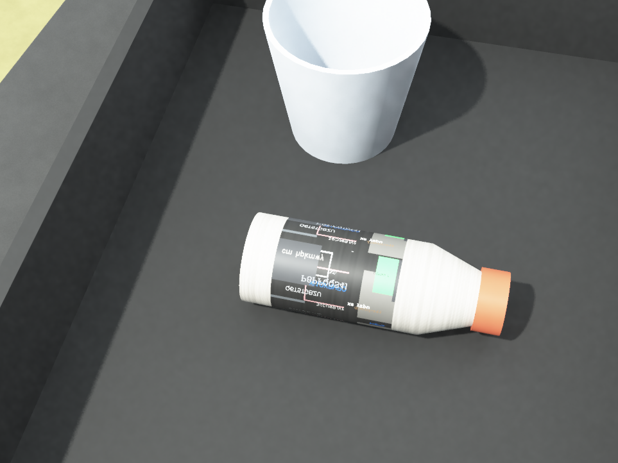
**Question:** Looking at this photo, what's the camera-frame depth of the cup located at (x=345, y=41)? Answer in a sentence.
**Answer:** The distance from the camera to the cup located at (x=345, y=41) is 51.4 centimeters.

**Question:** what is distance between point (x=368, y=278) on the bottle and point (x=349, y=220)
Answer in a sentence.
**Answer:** Going straight from point (x=368, y=278) on the bottle to point (x=349, y=220) covers 7.5 centimeters.

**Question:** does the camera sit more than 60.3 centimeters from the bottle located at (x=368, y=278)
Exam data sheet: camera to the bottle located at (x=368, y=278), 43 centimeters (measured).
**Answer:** No.

